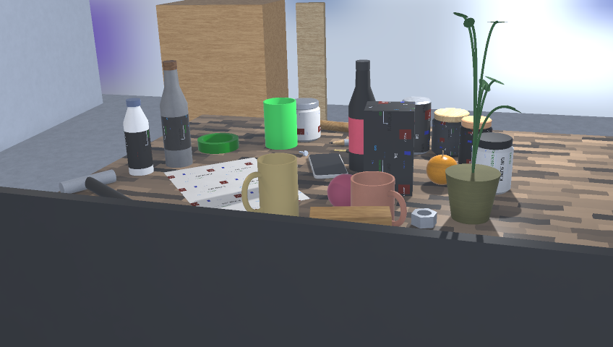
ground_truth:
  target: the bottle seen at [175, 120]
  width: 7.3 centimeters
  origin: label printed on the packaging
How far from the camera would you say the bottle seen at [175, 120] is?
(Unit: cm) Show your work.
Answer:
Physical size ≈ 7.3 cm (as stated)
Opposite edges: (160, 115), (187, 112)
Size in pixels = √((187 − 160)² + (115 − 112)²) = 27 px
Focal length ≈ 640 px
Depth = focal length × physical size / size in pixels = 640 × 7.3 / 27 = 173.0 cm
